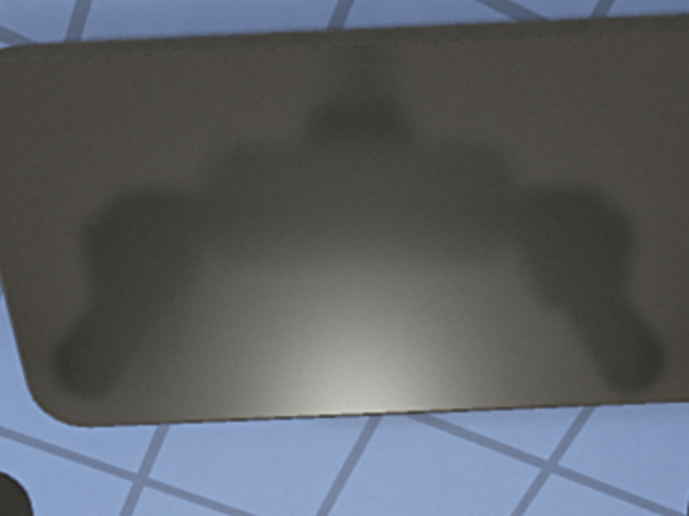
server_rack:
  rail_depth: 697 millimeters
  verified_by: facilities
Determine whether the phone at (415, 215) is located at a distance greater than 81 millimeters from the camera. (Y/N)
Y.
